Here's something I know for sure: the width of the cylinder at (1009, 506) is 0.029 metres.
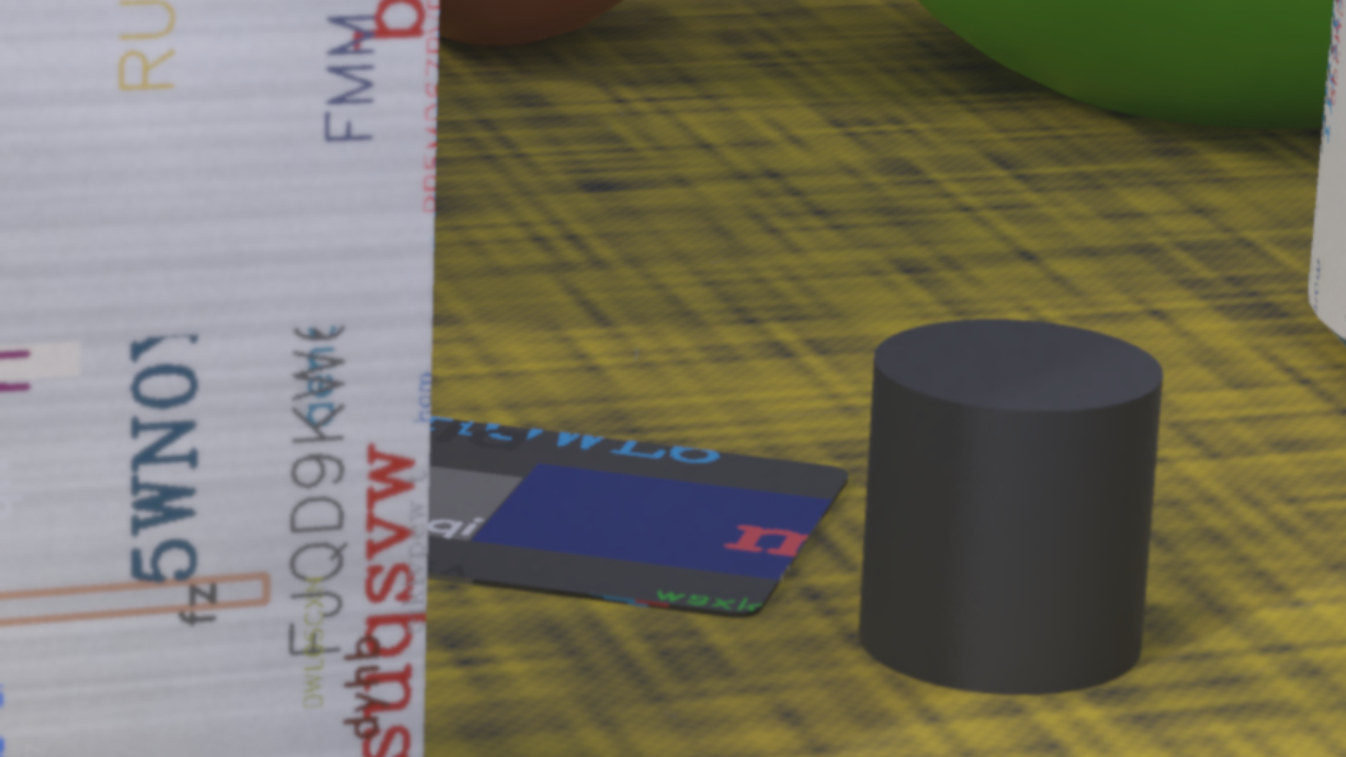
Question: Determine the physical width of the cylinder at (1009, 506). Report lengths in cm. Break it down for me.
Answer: Actual size ≈ 2.9 cm (from the question)
No estimate is needed, so the answer is 2.9 cm.
